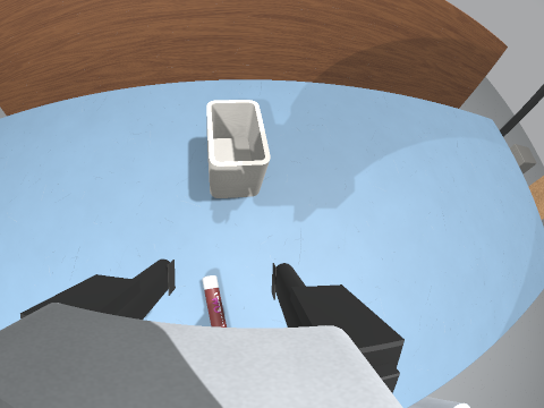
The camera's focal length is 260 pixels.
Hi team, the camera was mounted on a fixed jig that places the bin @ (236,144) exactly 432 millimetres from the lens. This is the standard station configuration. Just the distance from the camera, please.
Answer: The depth is 432 millimetres.
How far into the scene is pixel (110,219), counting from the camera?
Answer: 332 millimetres.
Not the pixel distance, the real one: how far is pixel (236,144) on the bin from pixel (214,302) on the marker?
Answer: It comes to 263 millimetres.
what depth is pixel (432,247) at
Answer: The depth is 432 millimetres.
